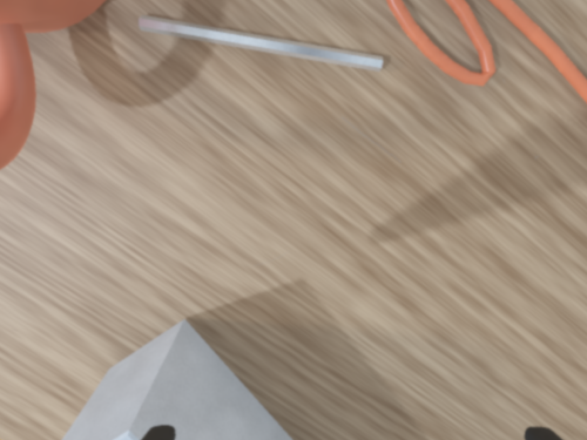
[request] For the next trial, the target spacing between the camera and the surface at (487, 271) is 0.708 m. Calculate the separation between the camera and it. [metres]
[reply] 0.162 m
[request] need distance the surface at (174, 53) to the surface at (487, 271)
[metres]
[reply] 0.131 m
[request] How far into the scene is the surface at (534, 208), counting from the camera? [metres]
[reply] 0.154 m
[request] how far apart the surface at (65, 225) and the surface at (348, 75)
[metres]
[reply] 0.112 m
